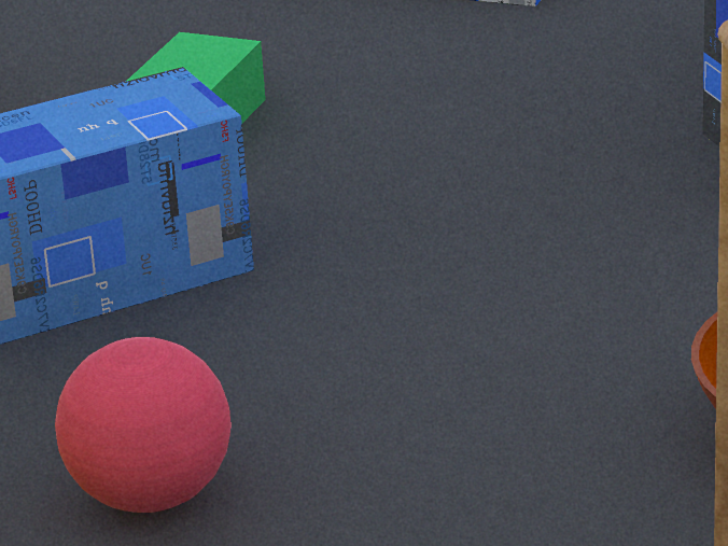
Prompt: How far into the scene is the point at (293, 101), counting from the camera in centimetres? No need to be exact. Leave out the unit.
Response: 132

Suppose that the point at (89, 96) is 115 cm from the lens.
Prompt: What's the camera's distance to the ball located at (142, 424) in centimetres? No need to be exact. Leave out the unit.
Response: 96

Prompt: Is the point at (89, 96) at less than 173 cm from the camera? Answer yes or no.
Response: yes

